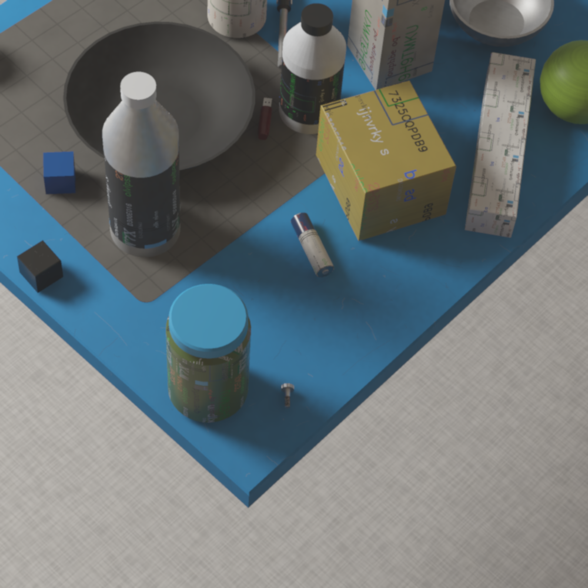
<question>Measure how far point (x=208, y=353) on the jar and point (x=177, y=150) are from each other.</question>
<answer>0.2 metres</answer>
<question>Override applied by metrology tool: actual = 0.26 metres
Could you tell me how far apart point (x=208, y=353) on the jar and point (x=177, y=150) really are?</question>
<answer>0.26 metres</answer>
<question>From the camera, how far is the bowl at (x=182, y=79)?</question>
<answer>2.17 metres</answer>
